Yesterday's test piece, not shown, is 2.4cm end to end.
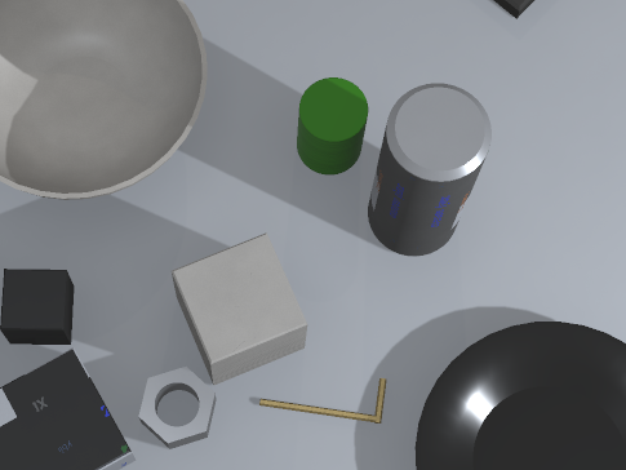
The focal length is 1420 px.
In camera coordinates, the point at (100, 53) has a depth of 86.4cm.
